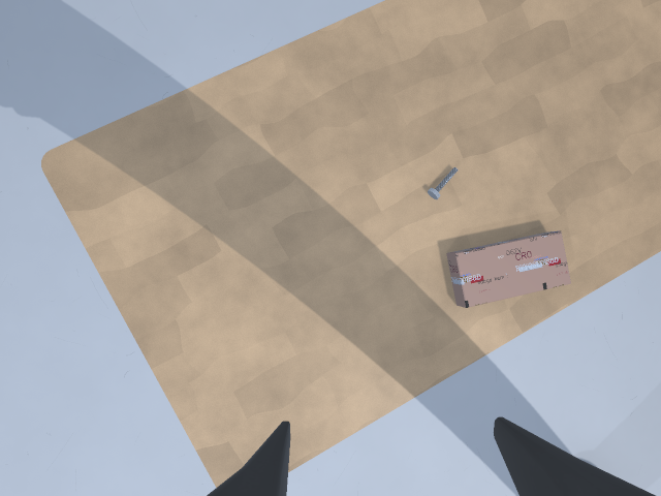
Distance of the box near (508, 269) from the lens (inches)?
around 15.1 in
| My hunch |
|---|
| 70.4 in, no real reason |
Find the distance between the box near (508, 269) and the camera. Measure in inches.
around 15.1 in
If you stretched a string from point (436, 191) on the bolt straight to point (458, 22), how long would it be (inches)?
around 6.6 in
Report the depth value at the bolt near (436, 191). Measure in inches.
around 15.2 in
